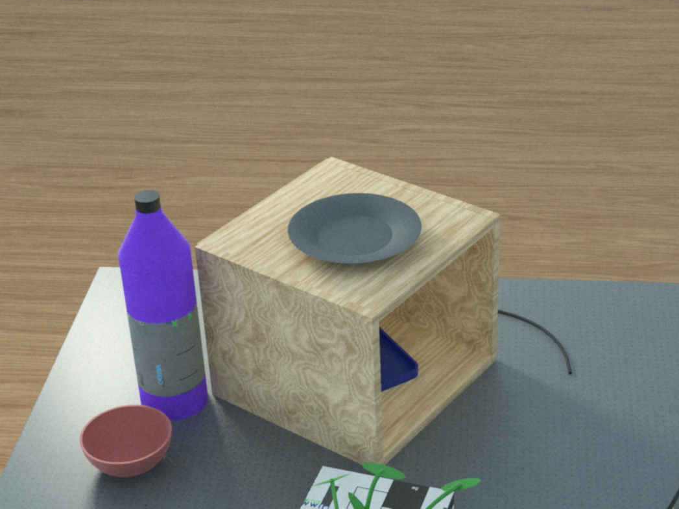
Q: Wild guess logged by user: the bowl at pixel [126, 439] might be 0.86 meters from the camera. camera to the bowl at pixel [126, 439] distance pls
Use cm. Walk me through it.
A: Real span ≈ 10.9 cm
Edge pixels: (83, 451), (171, 429)
Apparent span = sqrt((171 - 83)^2 + (451 - 429)^2) = 91 px
Focal length ≈ 1390 px
Depth = focal length * real span / apparent span = 1390 * 10.9 / 91 = 166.5 cm
